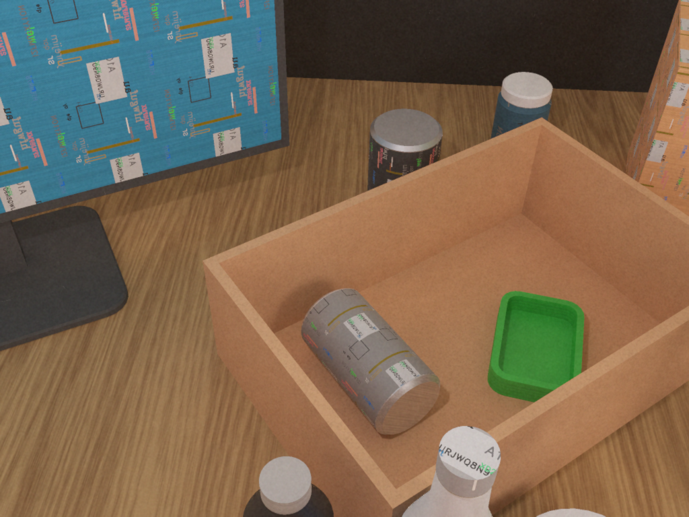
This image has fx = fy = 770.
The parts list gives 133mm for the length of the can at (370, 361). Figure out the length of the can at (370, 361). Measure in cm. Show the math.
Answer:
Real size = 13.3 cm (from the question)
There's nothing to calculate: the length is 13.3 cm.
